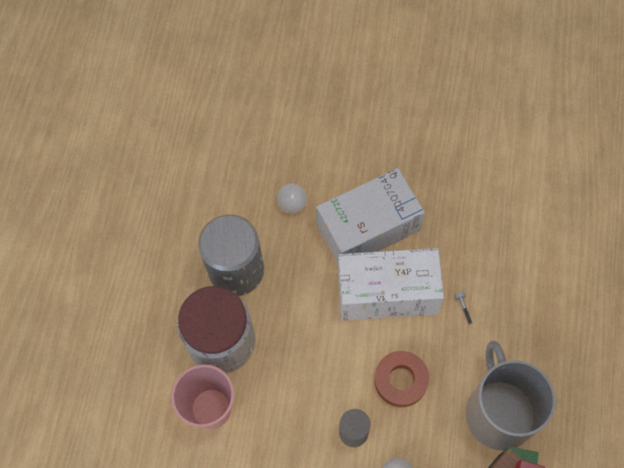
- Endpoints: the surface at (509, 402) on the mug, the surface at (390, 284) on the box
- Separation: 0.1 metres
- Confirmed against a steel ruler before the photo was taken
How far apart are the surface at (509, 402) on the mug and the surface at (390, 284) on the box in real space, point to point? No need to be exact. 0.1 metres.
